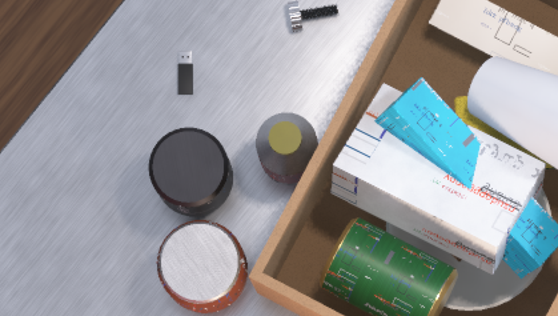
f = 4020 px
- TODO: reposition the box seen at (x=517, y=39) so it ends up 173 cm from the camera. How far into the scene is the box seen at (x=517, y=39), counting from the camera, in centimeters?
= 372
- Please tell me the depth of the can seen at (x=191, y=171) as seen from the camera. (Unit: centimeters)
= 371
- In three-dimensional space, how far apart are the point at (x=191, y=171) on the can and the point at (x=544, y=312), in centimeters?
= 37
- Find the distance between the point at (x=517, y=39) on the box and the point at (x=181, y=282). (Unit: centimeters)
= 38
